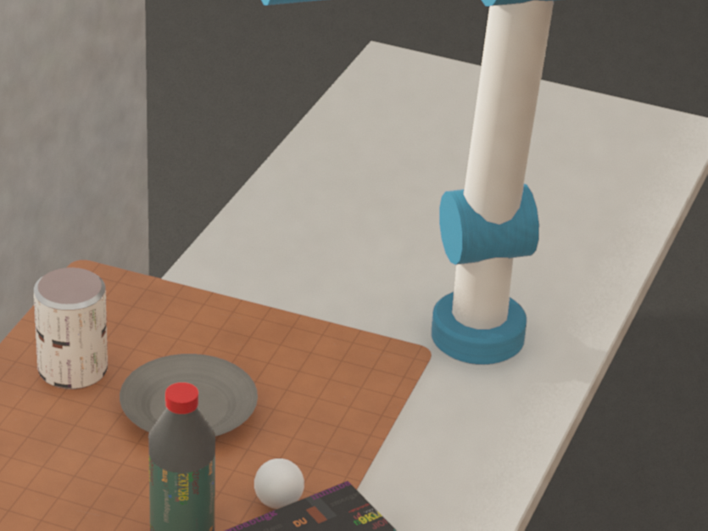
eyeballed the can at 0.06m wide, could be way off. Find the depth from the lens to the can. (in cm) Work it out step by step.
Physical span ≈ 7.3 cm
Opposite edges: (35, 329), (106, 327)
Apparent span = √((106 − 35)² + (329 − 327)²) = 71 px
Focal length ≈ 2000 px
Distance from the camera = focal length × physical span ÷ apparent span = 2000 × 7.3 ÷ 71 = 205.6 cm
